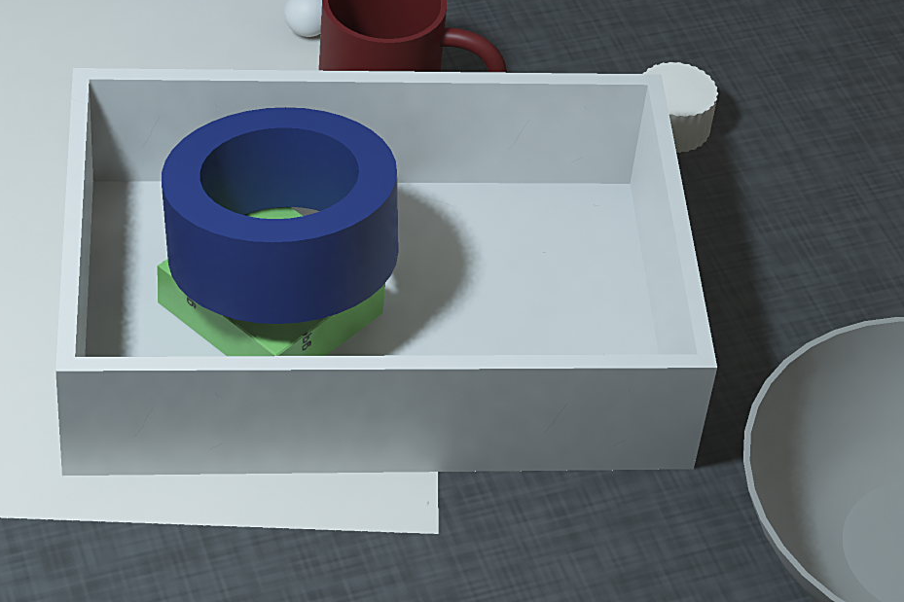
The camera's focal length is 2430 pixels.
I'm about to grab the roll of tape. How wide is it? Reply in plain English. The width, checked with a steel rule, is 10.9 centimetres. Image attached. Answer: 10.9 centimetres
